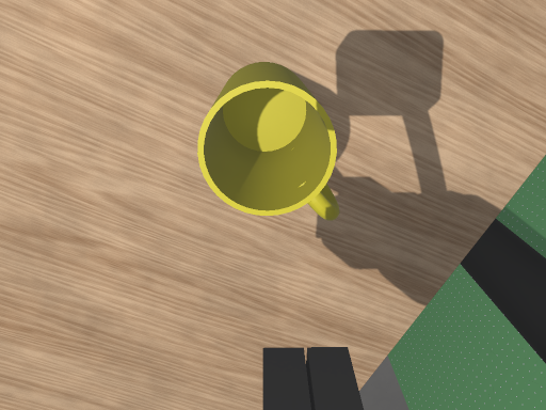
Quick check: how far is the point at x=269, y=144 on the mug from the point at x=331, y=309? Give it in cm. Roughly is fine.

about 17 centimeters

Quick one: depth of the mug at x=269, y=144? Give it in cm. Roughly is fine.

about 29 centimeters

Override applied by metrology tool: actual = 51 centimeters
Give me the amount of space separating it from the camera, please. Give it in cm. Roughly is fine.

51 centimeters

